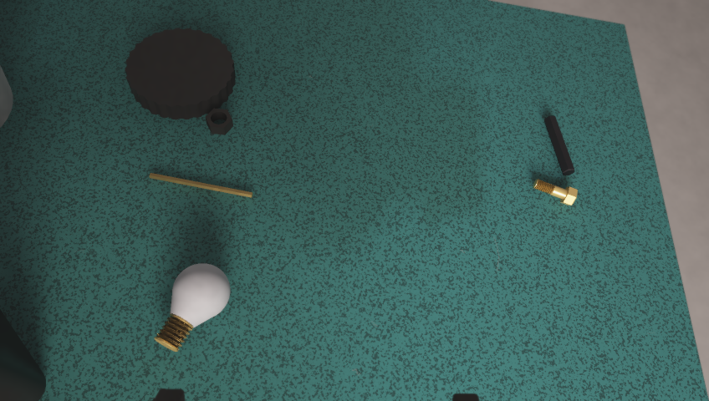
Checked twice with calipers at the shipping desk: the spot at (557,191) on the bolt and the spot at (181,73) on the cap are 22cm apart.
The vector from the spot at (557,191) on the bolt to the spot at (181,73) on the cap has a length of 22cm.
